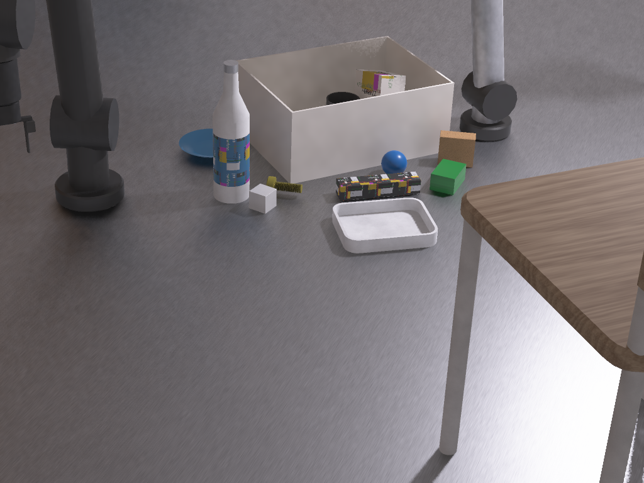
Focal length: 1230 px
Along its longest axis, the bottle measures 0.31m.
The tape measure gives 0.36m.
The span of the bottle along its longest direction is 0.36m.
